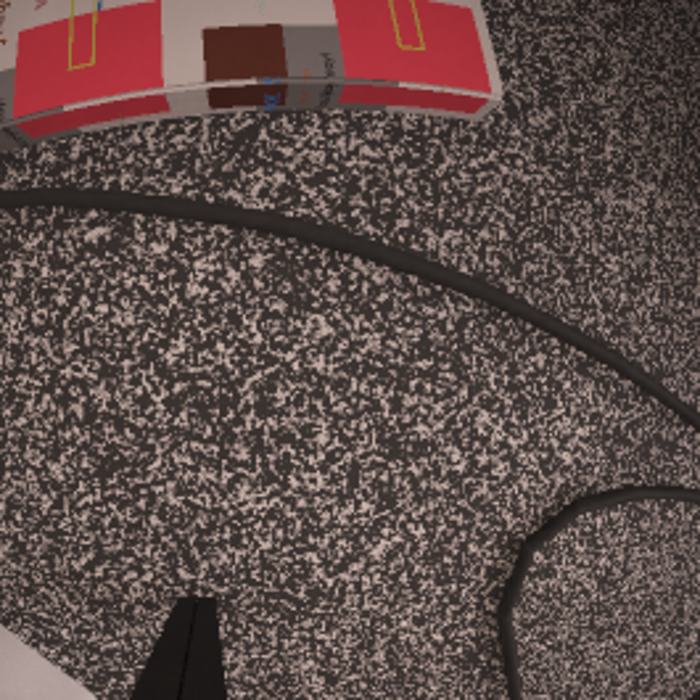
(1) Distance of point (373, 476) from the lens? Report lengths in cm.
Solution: 11.1 cm
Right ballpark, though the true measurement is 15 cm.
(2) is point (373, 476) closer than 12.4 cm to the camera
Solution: No
